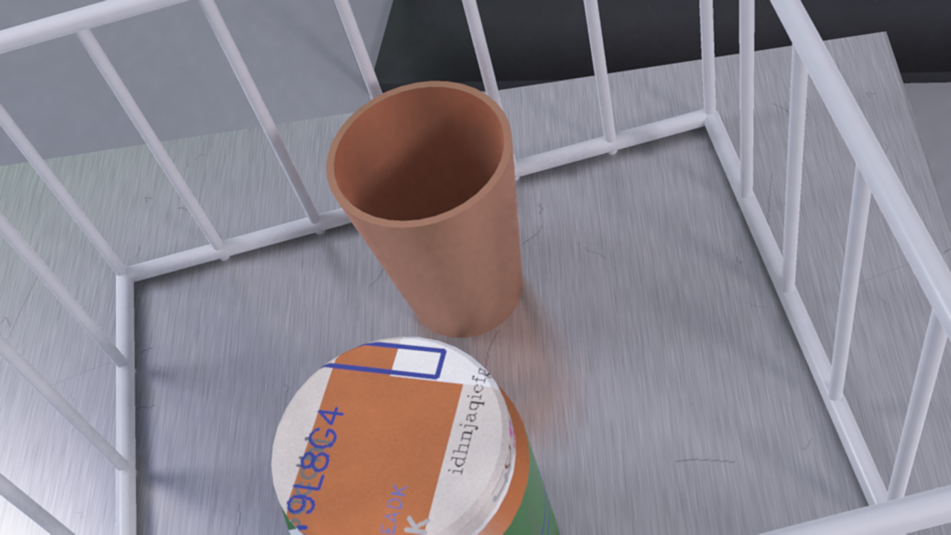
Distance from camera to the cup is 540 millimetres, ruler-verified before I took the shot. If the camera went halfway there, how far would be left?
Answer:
270 millimetres
